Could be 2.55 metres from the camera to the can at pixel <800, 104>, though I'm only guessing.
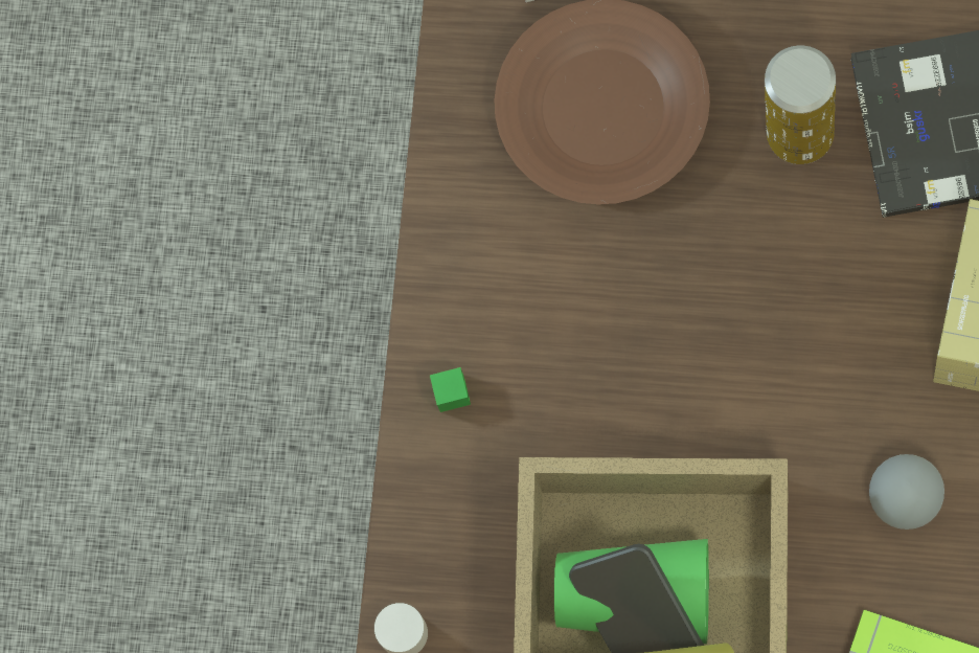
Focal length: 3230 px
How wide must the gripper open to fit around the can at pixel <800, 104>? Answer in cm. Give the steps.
Depth ≈ 240.9 cm
Opposite edges: (766, 105), (834, 105)
Size in the image = 834 - 766 = 68 px
Physical size = depth * size in the image / focal length = 240.9 * 68 / 3230 = 5.1 cm
